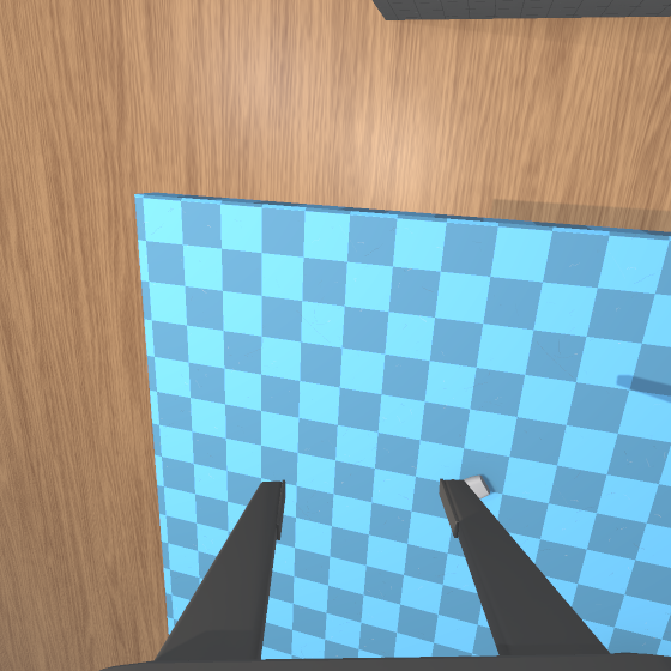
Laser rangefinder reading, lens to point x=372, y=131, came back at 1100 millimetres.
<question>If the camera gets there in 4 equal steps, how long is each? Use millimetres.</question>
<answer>275 millimetres</answer>
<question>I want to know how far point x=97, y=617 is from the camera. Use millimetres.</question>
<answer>1885 millimetres</answer>
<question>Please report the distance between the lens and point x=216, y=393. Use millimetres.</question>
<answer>371 millimetres</answer>
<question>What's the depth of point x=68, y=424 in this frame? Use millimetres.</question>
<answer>1620 millimetres</answer>
